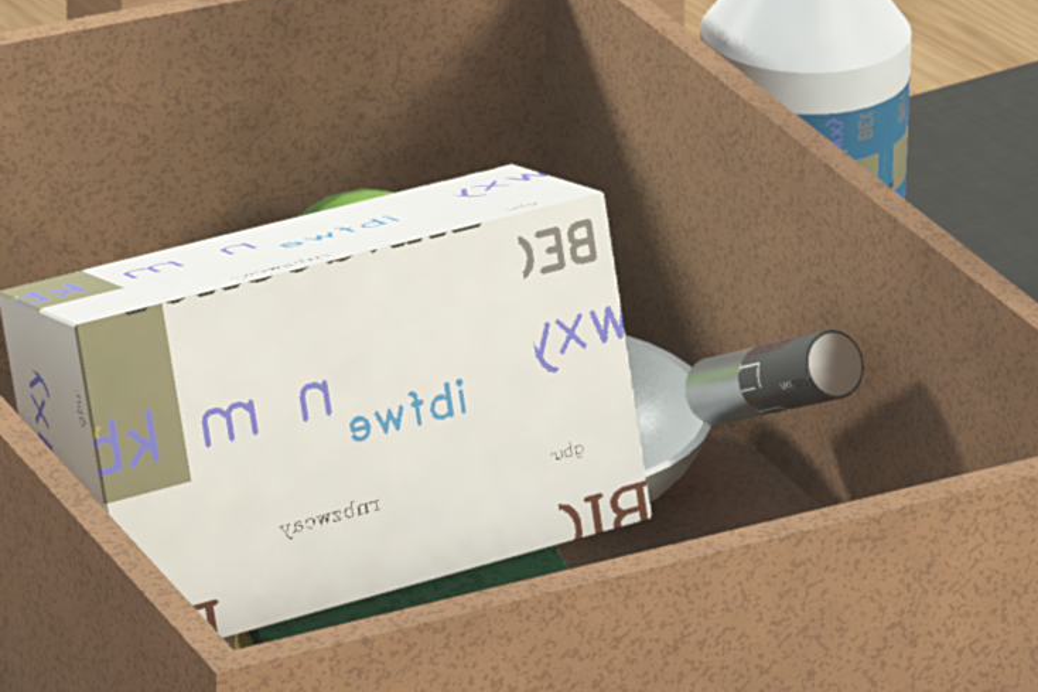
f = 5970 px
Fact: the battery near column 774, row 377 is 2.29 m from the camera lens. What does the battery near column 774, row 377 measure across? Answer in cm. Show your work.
Distance from the camera = 229.0 cm (given)
Edges: (766, 343), (781, 411)
Size in pixels = √((781 - 766)² + (411 - 343)²) = 70 px
True size = distance from the camera · size in pixels / focal length = 229.0 · 70 / 5970 = 2.7 cm
